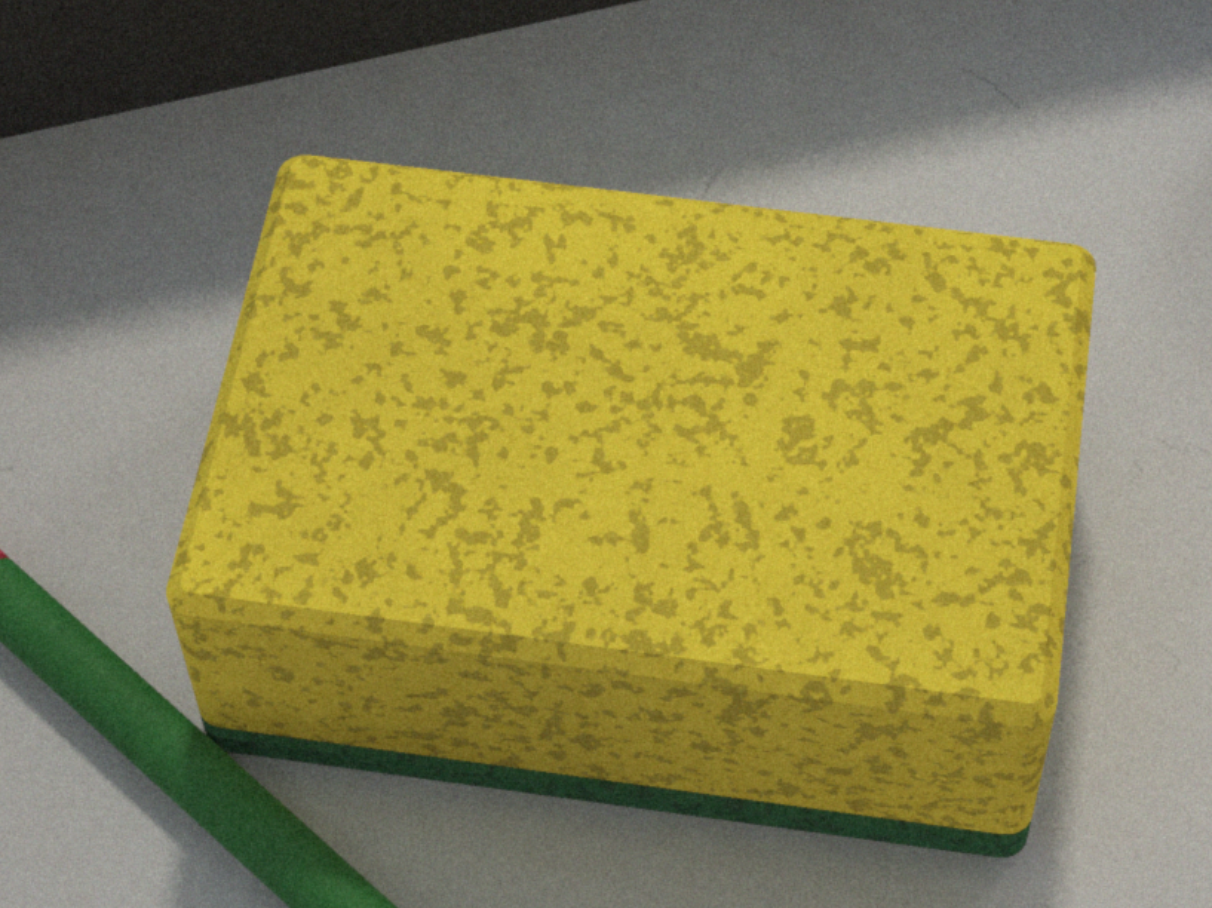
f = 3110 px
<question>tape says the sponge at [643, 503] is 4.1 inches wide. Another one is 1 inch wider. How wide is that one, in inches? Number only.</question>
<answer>5.1</answer>
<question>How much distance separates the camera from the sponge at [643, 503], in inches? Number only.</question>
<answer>14.6</answer>
